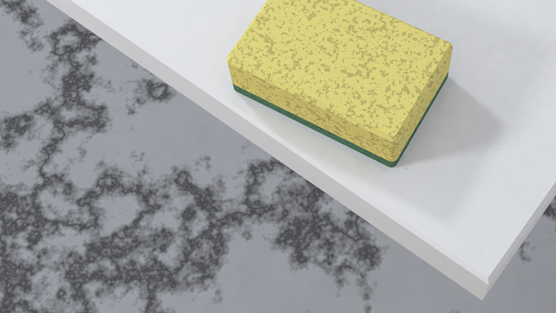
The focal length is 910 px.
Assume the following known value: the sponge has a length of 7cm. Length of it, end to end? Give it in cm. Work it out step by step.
Real span = 7.0 cm, as given
Answer: 7.0 cm
